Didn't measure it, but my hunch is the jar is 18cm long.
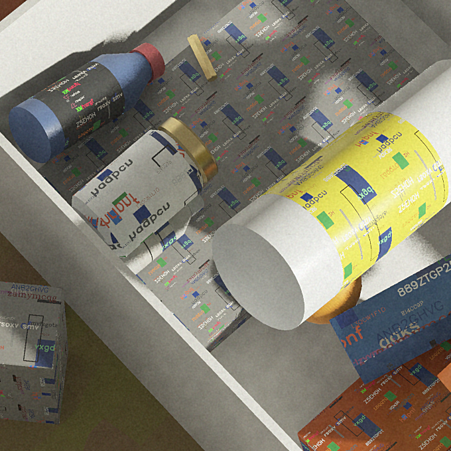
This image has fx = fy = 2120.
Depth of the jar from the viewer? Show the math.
Physical size ≈ 10.6 cm
Opposite edges: (94, 230), (199, 139)
Apparent size = sqrt((199 - 94)^2 + (230 - 139)^2) = 139 px
Distance = focal length * physical size / apparent size = 2120 * 10.6 / 139 = 161.7 cm
